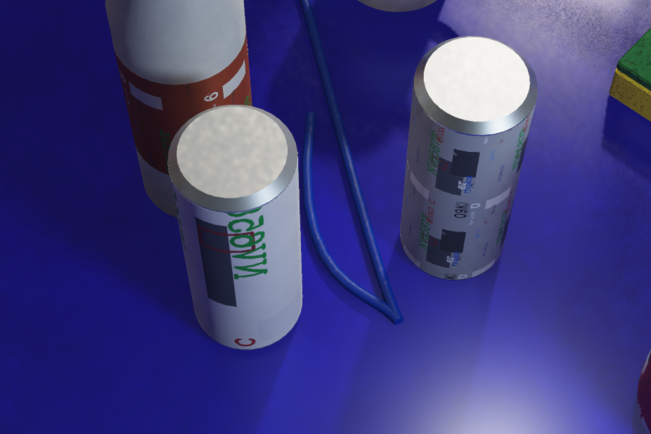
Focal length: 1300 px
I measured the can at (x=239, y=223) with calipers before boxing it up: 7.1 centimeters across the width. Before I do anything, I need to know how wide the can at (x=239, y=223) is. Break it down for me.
Actual size = 7.1 cm, as given
No estimate is needed, so the answer is 7.1 cm.
